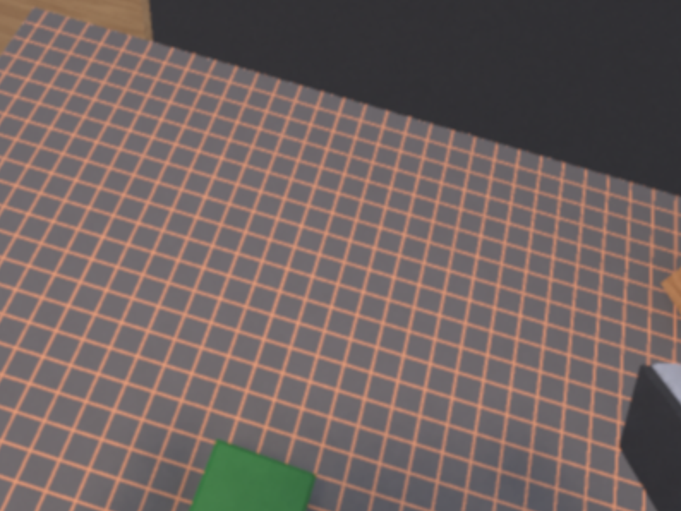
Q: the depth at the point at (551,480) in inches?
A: 11.1 in.
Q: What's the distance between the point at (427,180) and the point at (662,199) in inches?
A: 4.7 in.
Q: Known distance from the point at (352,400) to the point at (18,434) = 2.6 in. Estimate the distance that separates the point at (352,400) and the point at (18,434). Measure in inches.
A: 2.6 in.
